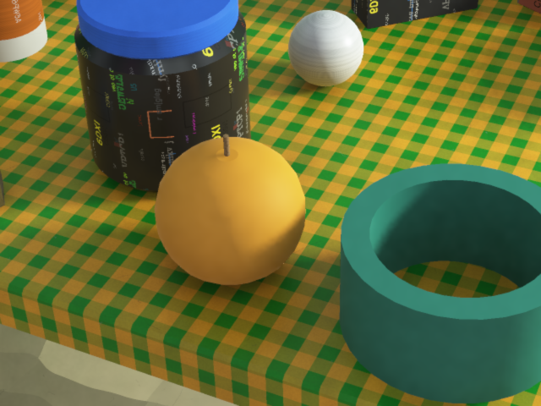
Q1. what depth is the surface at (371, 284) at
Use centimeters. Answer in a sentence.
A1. That's 45.3 cm.

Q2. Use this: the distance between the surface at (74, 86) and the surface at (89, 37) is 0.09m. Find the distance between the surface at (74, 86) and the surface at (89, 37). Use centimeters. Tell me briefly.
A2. 9 cm

